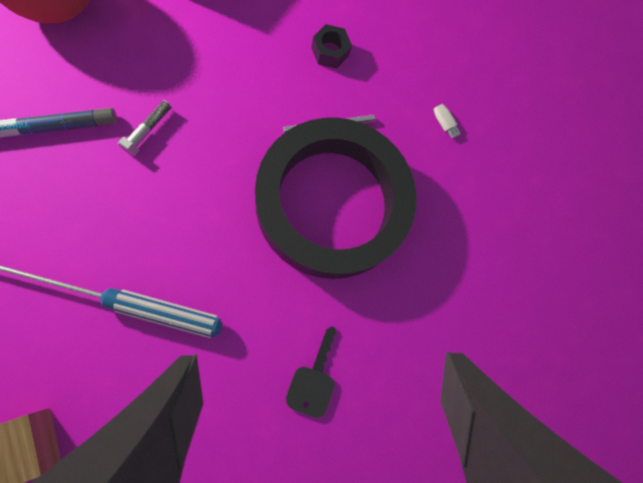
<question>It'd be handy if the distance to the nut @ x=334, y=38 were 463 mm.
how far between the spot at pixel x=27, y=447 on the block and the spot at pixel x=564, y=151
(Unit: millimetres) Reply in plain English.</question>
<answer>They're about 406 mm apart.</answer>
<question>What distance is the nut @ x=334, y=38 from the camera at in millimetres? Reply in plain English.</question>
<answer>Estimated at 342 mm.</answer>
